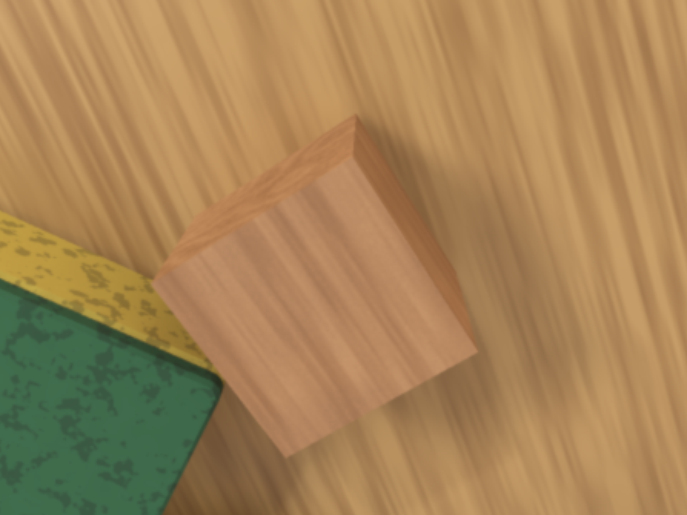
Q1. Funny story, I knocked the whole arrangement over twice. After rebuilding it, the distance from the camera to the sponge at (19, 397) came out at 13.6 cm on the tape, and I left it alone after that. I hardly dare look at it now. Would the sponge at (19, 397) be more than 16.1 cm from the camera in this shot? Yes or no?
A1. no

